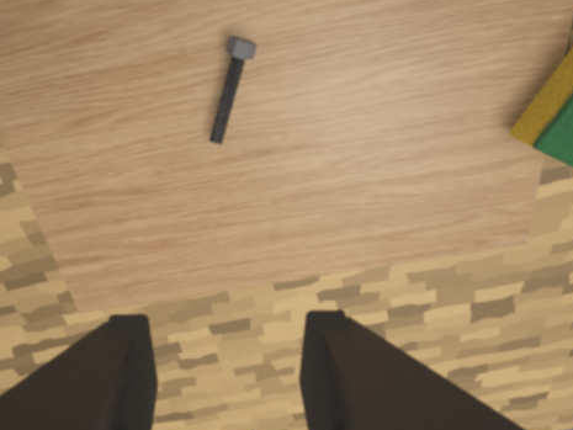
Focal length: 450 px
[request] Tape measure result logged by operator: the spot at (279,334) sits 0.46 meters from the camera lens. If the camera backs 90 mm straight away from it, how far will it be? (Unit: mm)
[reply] 550 mm.
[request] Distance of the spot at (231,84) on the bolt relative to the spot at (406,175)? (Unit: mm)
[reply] 164 mm.
